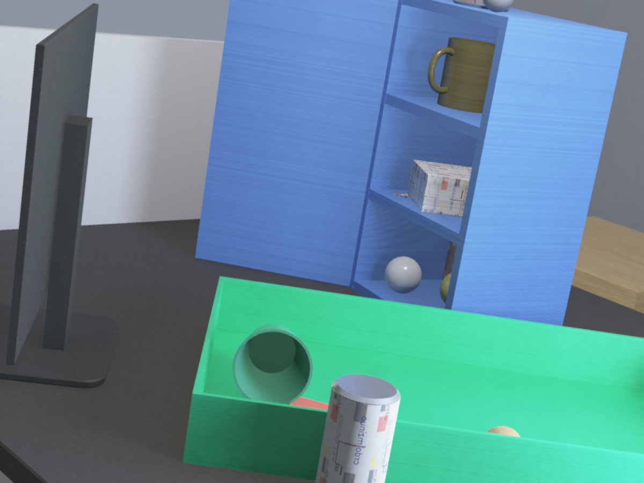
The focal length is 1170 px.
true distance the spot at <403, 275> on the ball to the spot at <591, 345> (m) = 0.32
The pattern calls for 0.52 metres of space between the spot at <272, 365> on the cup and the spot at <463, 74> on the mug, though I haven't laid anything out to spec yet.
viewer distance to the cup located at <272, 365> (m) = 1.39
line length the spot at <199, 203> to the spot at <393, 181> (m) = 0.44
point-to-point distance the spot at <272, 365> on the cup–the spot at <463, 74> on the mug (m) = 0.55
